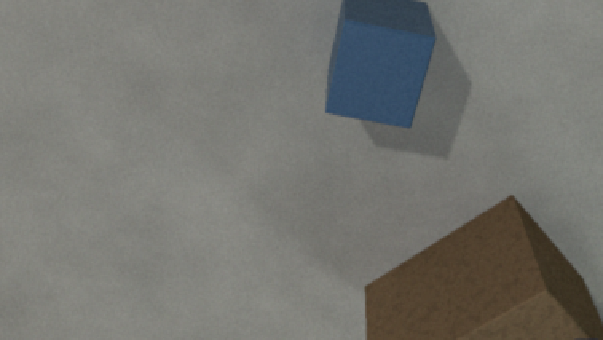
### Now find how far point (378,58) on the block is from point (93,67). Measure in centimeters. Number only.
13.6

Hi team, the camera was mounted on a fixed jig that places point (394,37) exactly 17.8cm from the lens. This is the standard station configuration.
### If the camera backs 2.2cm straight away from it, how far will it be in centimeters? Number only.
20

